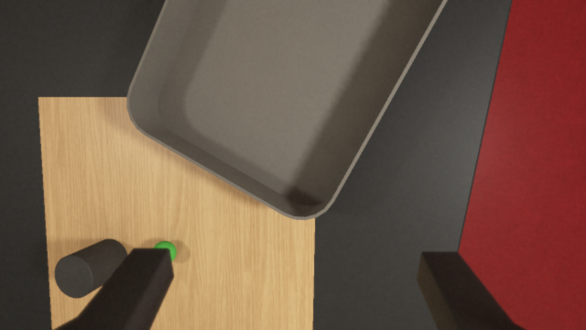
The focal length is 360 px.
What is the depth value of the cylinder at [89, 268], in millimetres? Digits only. 345
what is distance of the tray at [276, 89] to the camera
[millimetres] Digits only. 346
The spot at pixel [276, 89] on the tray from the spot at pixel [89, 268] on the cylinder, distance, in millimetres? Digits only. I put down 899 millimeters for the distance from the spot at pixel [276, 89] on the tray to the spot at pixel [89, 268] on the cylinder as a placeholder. 250
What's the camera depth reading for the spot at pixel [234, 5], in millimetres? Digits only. 346
